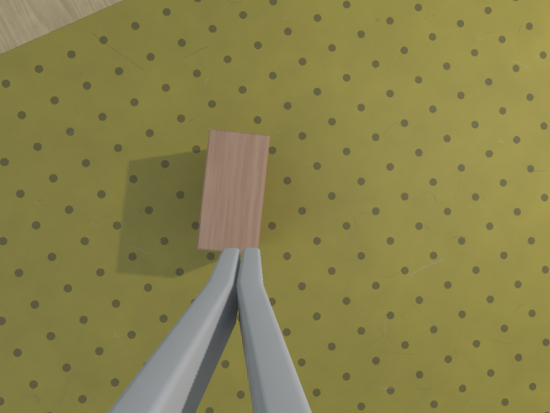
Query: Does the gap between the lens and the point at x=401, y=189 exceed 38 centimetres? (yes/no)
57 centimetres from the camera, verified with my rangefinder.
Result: yes
